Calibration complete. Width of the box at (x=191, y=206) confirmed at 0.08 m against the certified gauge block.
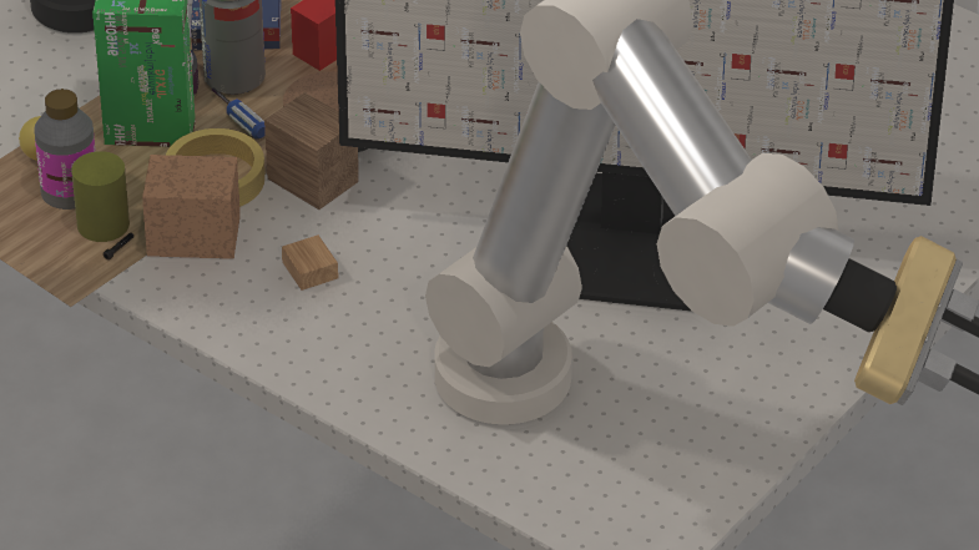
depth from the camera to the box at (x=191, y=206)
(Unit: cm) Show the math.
True size ≈ 8.0 cm (from the question)
Edges: (143, 205), (238, 208)
Size in the image = sqrt((238 - 143)^2 + (208 - 205)^2) = 95 px
Focal length ≈ 3420 px
Distance = focal length * true size / size in the image = 3420 * 8.0 / 95 = 288.0 cm
